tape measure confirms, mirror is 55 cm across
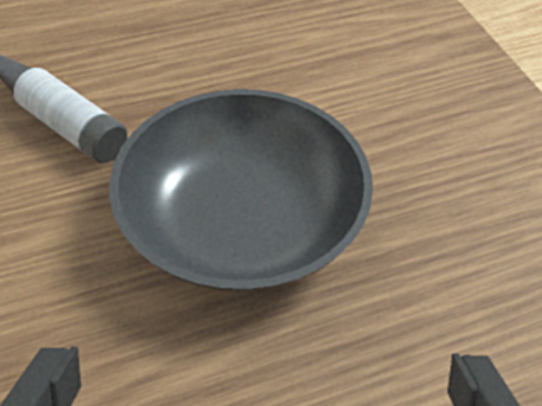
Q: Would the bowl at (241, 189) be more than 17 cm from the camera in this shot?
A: Yes
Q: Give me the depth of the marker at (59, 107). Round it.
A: It's roughly 25 cm from the lens.
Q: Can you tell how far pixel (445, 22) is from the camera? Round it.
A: Approximately 32 cm.
